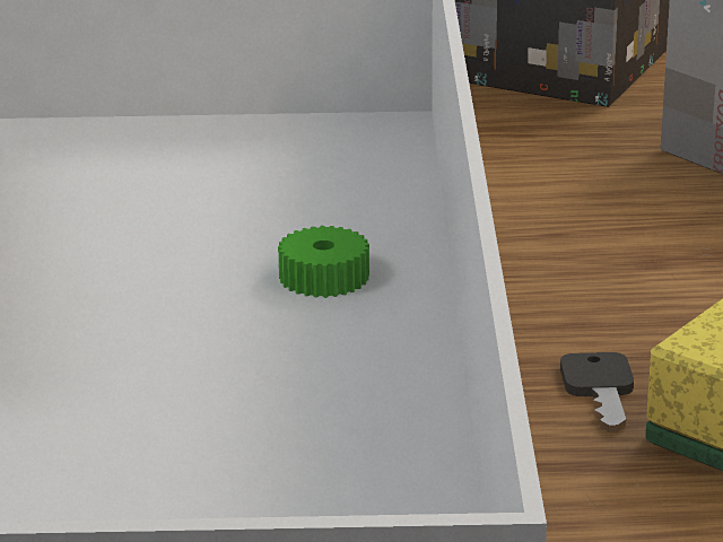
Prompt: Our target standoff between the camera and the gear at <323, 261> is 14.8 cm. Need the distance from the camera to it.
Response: 63.1 cm

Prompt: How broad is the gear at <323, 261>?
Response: 2.9 cm

